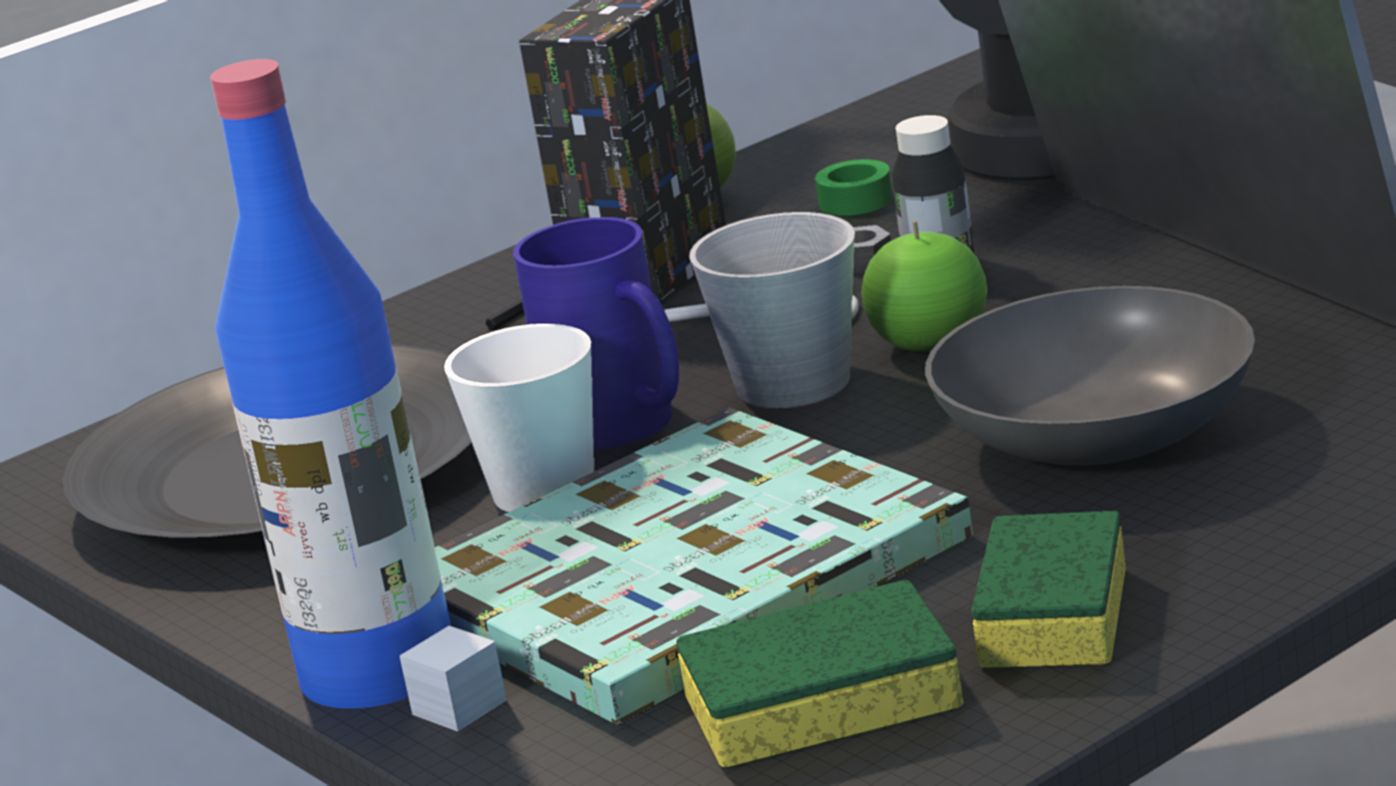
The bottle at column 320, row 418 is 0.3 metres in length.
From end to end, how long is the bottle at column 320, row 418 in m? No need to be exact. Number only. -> 0.3
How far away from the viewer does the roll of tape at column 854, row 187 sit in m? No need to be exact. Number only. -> 1.9
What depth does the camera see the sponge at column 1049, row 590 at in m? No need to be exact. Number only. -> 1.3
